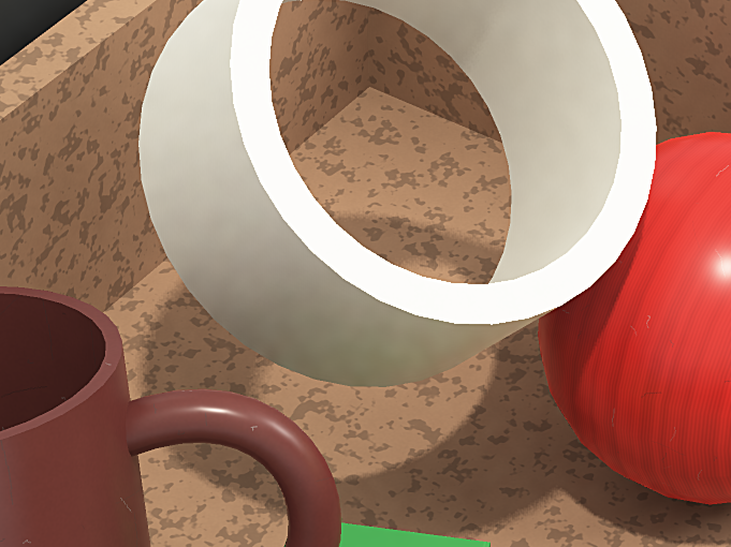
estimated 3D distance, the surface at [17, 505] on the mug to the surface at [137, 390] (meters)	0.159
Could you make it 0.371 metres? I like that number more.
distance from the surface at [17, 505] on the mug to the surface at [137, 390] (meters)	0.159
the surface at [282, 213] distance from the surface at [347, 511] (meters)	0.113
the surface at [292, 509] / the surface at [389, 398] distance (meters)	0.127
